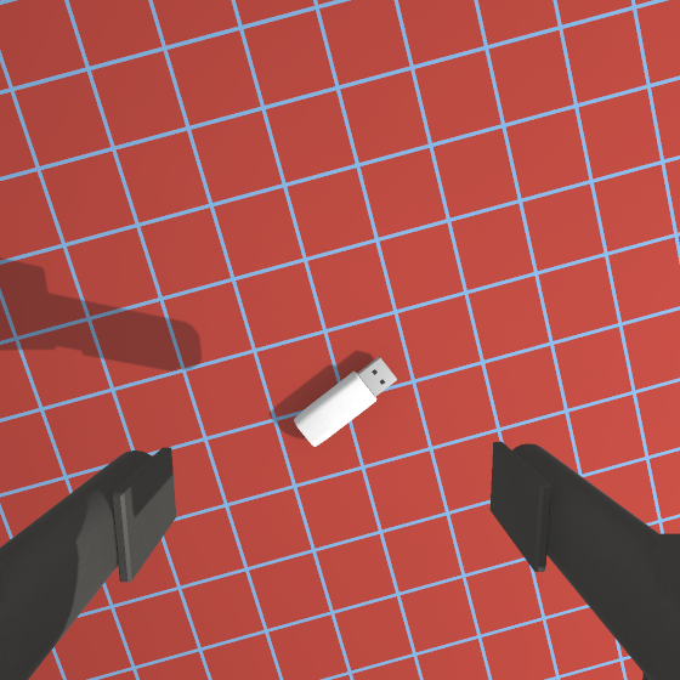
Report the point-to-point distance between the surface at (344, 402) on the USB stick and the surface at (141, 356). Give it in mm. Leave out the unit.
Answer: 89
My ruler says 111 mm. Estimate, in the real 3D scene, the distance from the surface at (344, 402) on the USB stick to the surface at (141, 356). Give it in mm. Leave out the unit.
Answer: 111
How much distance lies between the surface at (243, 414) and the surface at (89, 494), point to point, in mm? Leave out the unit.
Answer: 114
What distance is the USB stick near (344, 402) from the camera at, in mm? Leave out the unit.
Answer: 187
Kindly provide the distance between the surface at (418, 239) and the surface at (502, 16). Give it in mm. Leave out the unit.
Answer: 119
